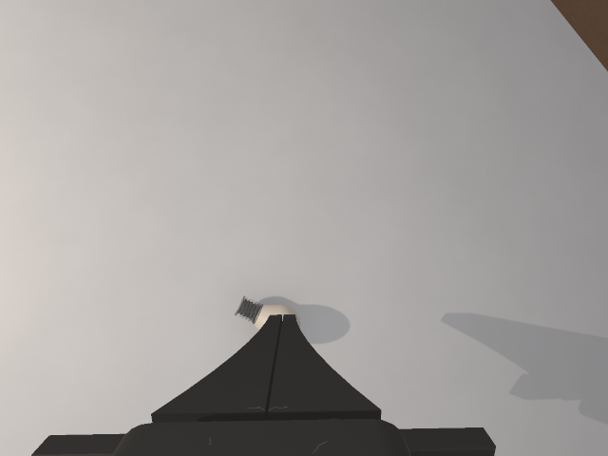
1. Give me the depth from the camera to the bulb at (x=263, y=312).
7 inches.
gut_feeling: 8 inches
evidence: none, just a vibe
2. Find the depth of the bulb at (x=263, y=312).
7 inches.
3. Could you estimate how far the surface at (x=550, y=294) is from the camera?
10 inches.
